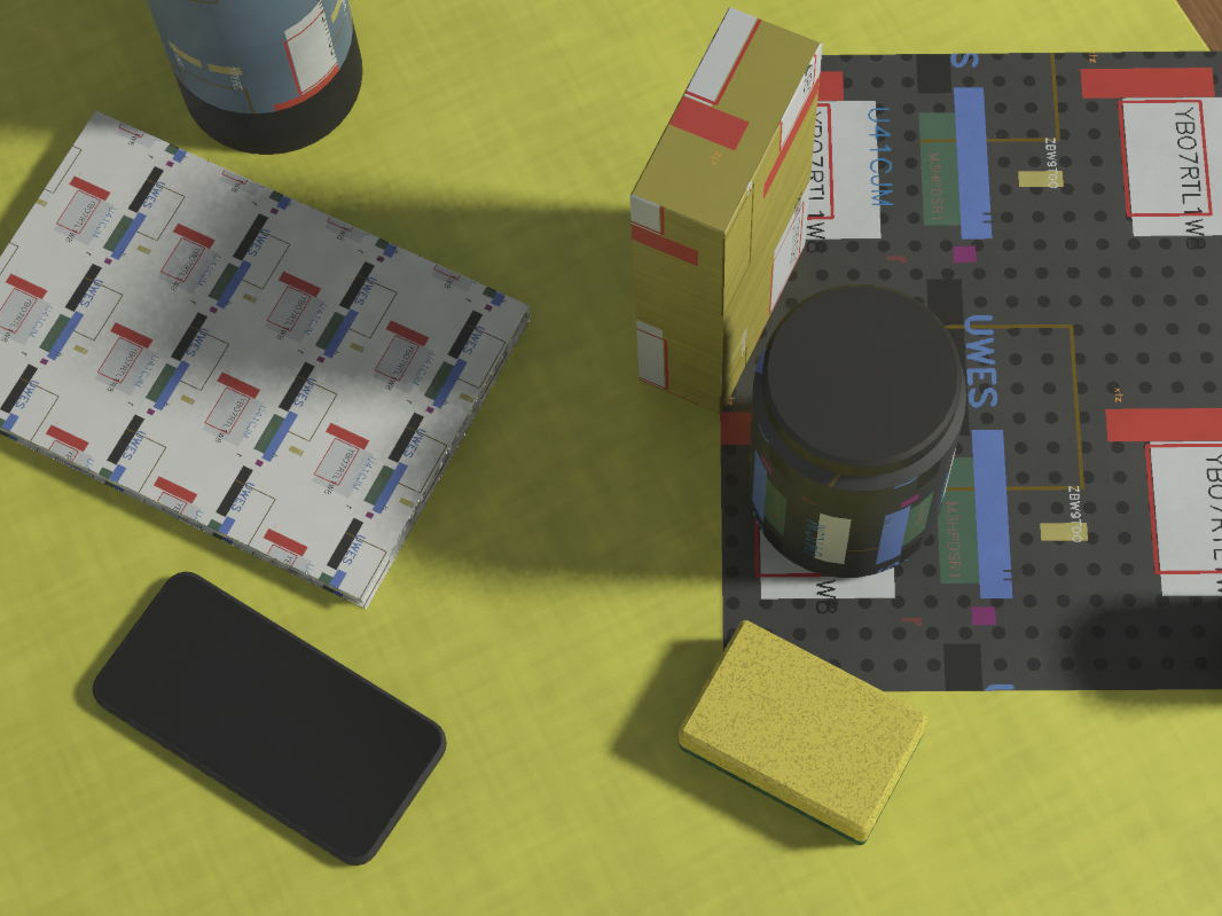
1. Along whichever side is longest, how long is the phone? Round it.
15 centimetres
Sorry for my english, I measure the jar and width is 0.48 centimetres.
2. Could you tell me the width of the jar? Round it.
0.48 centimetres can't be right. It looks like about 8 centimetres.
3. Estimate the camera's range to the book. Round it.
117 centimetres
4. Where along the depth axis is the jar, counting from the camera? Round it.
102 centimetres
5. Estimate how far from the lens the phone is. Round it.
111 centimetres
